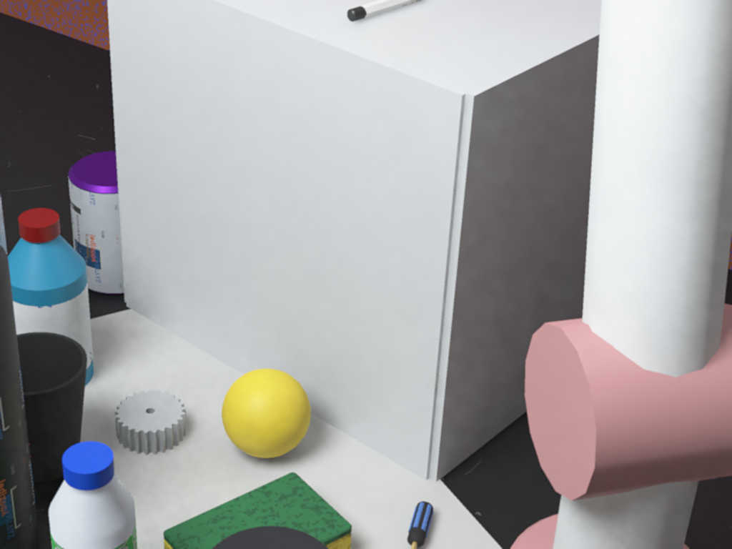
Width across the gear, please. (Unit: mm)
~52 millimeters
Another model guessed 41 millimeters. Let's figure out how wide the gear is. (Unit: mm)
~52 millimeters
